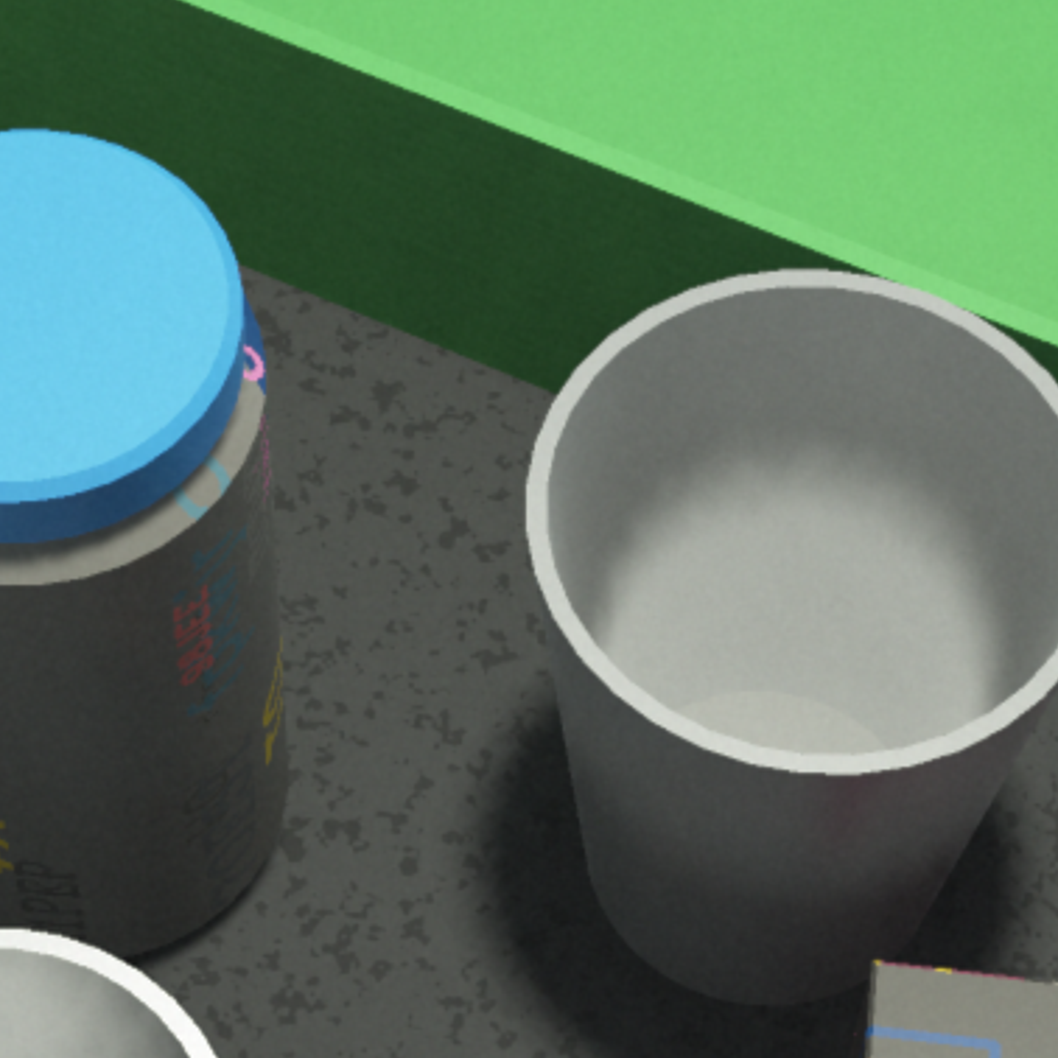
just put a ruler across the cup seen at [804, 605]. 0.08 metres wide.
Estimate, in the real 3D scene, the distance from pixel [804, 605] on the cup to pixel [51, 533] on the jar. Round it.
I get 0.16 metres.
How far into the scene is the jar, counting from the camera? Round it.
The camera is 0.53 metres from the jar.
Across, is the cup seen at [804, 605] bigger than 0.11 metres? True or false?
False
